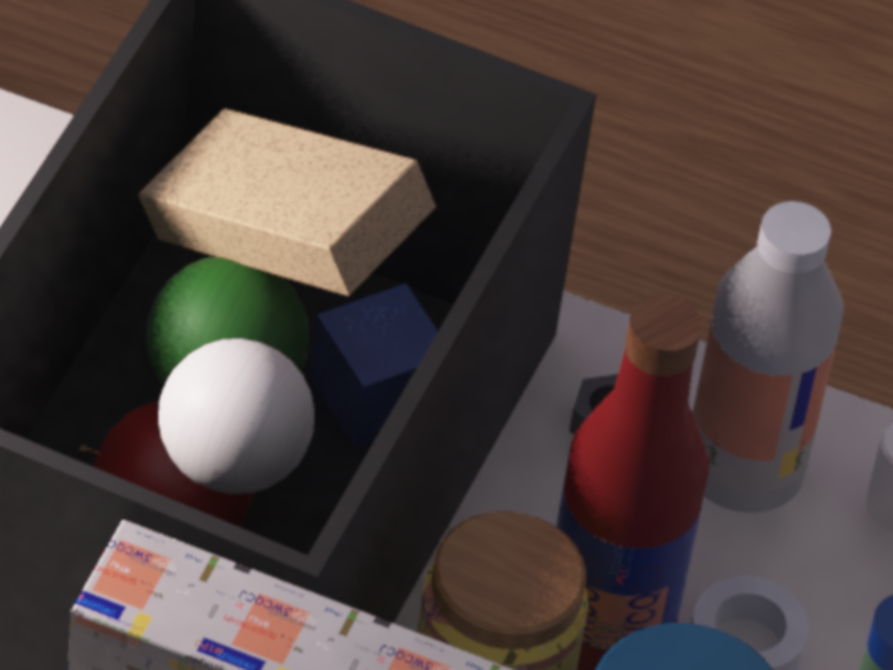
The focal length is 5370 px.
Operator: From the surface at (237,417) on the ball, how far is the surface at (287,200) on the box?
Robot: approx. 0.4ft
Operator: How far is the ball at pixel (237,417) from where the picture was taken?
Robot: approx. 7.5ft
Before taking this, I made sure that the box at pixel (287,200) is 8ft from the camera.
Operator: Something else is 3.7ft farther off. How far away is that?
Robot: 11.7ft
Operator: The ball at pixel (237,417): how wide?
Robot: approx. 0.2ft
